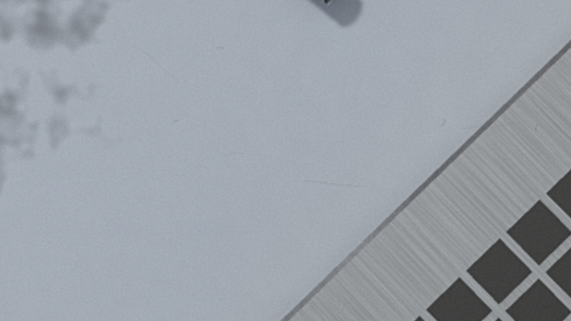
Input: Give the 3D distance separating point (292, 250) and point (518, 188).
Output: 8.1 cm
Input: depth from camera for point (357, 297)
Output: 90.3 cm
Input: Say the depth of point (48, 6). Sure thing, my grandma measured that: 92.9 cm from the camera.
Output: 92.9 cm
